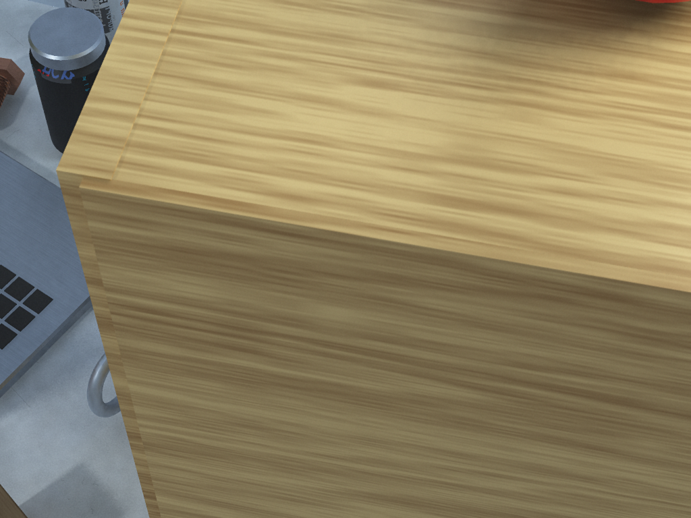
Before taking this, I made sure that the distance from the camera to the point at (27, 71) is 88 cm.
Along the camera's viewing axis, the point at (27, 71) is 88 cm out.
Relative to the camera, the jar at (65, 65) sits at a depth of 75 cm.
